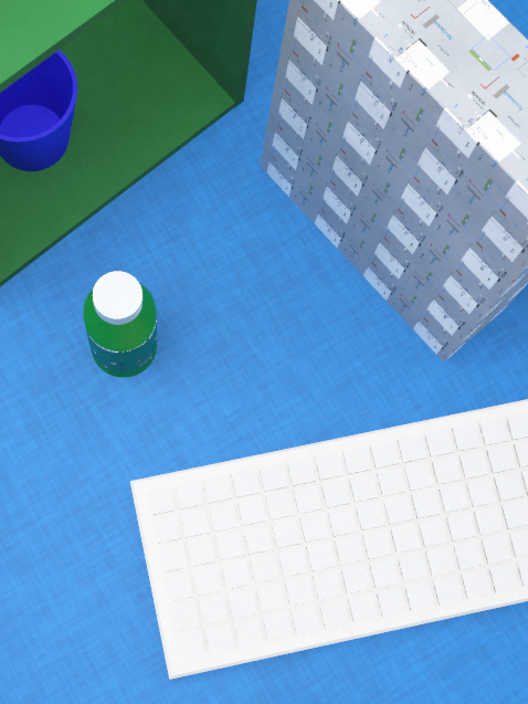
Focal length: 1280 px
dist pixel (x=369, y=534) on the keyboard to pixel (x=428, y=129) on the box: 29.2 cm
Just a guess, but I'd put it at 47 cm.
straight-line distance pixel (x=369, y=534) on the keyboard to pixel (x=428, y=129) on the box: 29.2 cm
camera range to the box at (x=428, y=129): 67.5 cm
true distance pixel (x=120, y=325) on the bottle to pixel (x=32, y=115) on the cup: 21.3 cm
